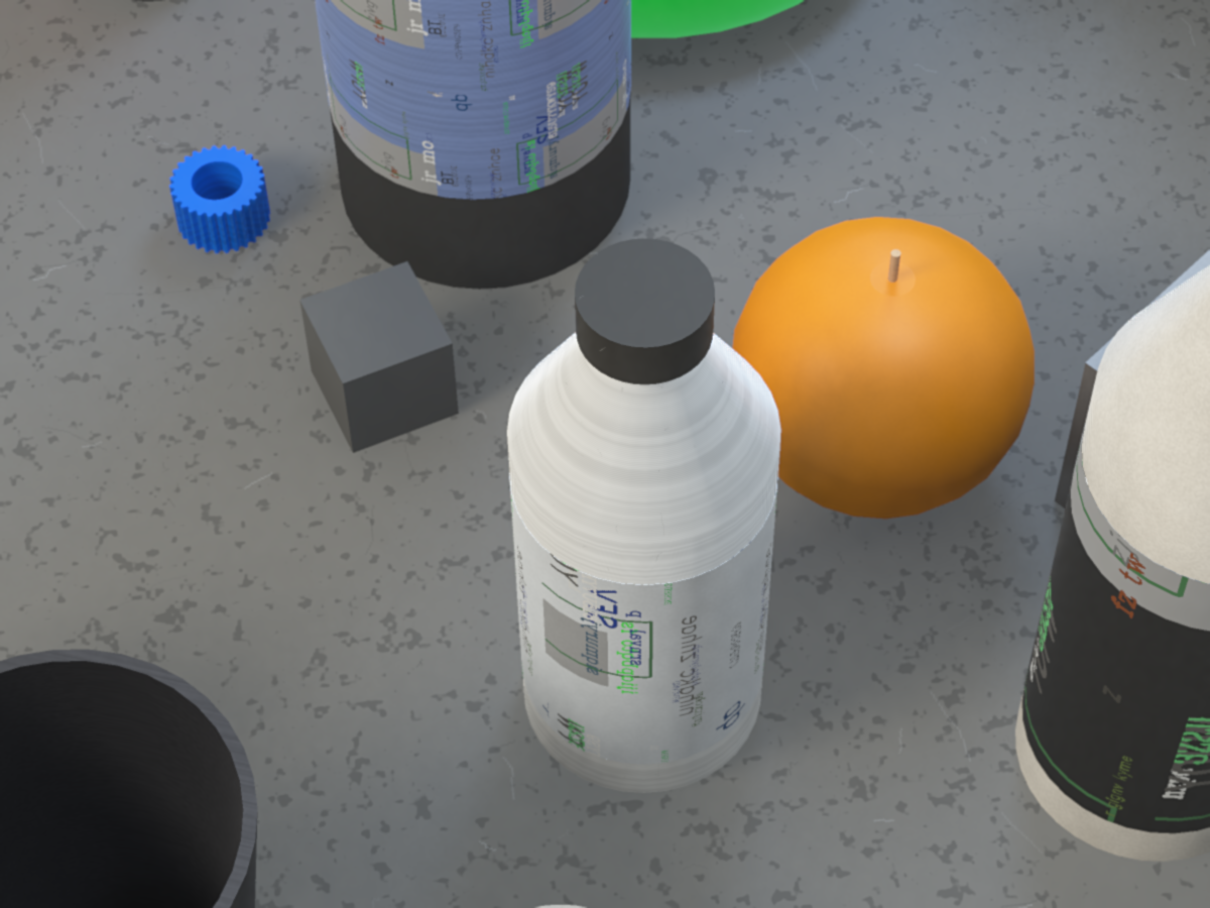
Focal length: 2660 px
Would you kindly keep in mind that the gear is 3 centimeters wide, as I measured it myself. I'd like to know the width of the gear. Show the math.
Physical span = 3.0 cm, as given
No estimate is needed, so the answer is 3.0 cm.
